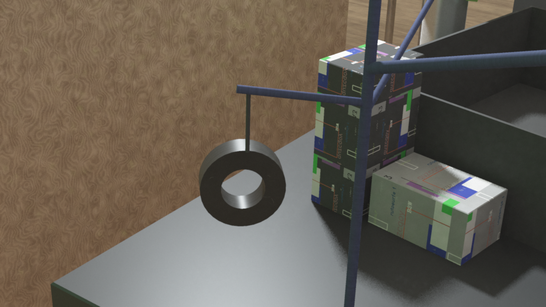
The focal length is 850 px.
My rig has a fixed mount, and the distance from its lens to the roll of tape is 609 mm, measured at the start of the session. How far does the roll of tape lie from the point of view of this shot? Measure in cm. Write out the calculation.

Distance ≈ 60.9 cm, as given
No estimate is needed, so the answer is 60.9 cm.
